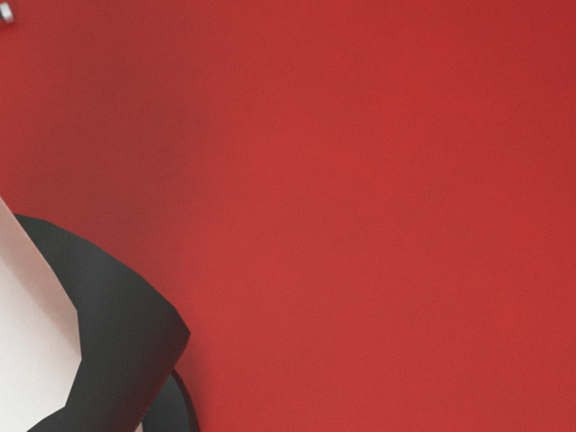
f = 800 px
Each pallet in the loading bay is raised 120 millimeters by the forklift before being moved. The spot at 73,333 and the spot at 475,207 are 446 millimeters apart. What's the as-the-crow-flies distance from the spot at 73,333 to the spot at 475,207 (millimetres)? 446 millimeters.
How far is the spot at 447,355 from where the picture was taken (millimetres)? Roughly 680 millimeters.
